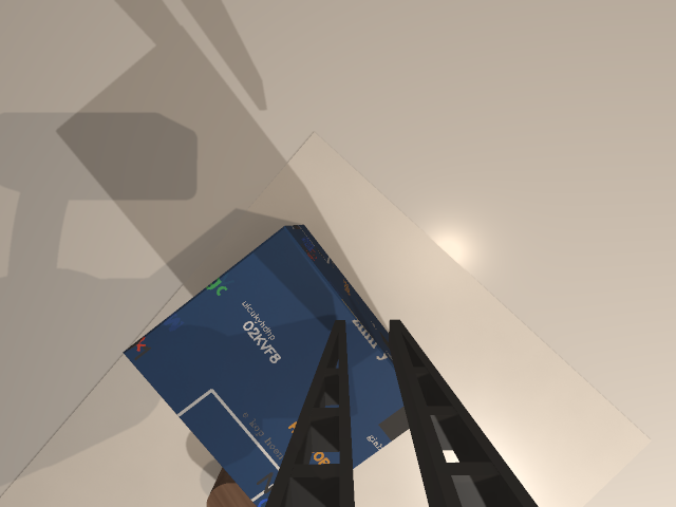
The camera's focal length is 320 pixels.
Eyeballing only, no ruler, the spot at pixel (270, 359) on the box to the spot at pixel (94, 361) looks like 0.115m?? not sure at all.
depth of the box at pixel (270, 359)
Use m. about 0.119 m
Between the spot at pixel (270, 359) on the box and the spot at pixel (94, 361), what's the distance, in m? about 0.147 m
